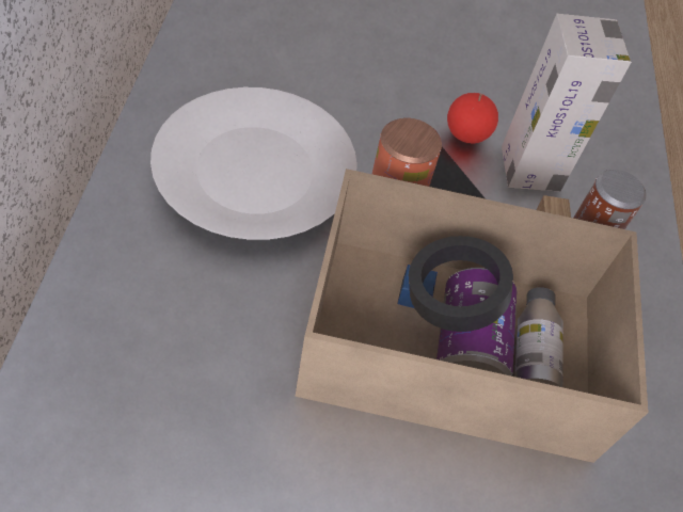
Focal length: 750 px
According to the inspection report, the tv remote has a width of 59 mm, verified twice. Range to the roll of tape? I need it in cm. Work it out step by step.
Physical span ≈ 9.8 cm
Edge pixels: (409, 283), (511, 283)
Apparent span = 511 − 409 = 102 px
Distance from the camera = focal length × physical span / apparent span = 750 × 9.8 / 102 = 72.1 cm
